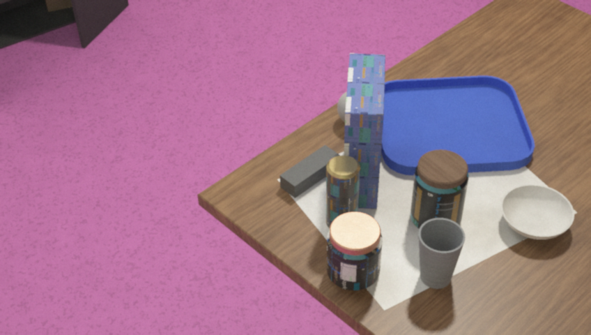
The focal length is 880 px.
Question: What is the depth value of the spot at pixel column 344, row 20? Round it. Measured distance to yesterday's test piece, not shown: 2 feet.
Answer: 11 feet

